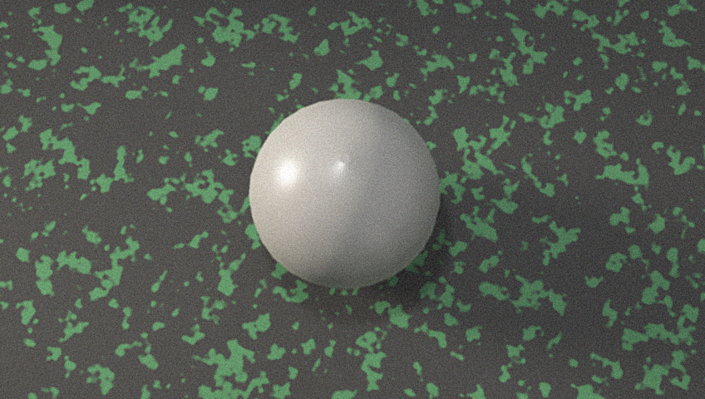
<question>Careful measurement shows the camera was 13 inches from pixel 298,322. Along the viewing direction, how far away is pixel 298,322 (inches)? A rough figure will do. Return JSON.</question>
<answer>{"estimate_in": 13}</answer>
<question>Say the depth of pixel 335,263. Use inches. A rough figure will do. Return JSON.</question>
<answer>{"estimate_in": 11}</answer>
